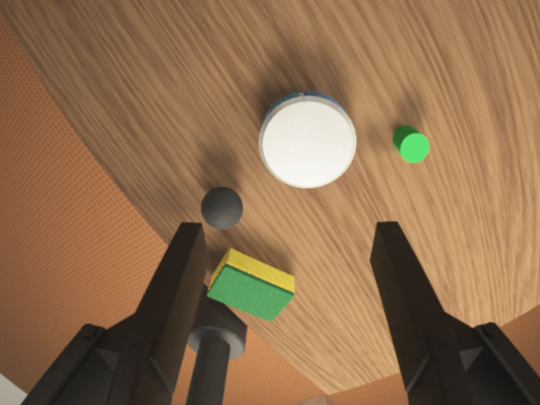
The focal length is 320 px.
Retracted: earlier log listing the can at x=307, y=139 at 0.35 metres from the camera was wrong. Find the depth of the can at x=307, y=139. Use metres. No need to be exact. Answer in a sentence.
The distance from the camera to the can at x=307, y=139 is 0.27 metres.
